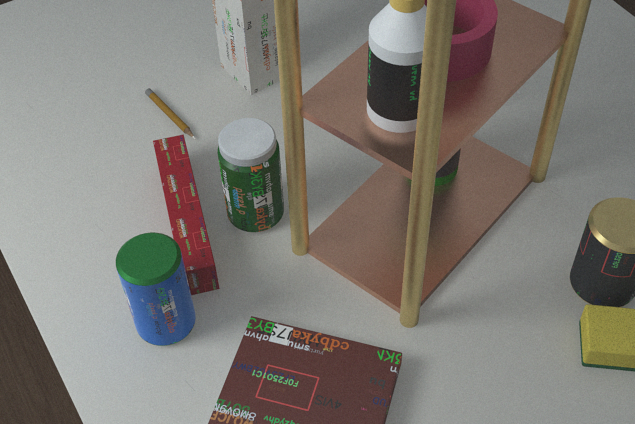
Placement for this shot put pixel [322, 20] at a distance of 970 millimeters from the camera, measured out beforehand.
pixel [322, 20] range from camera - 970 millimeters
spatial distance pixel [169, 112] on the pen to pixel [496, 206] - 322 millimeters
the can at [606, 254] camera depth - 682 millimeters
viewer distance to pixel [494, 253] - 771 millimeters
